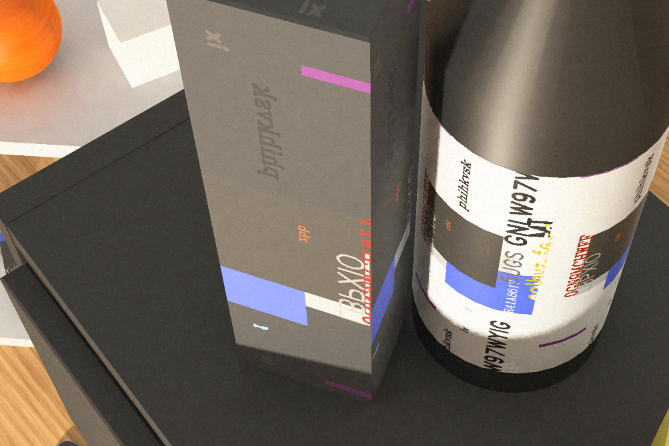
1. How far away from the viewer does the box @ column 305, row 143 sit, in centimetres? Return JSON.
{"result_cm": 28.7}
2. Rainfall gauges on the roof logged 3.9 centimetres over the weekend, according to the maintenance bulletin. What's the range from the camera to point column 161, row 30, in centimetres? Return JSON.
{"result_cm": 83.6}
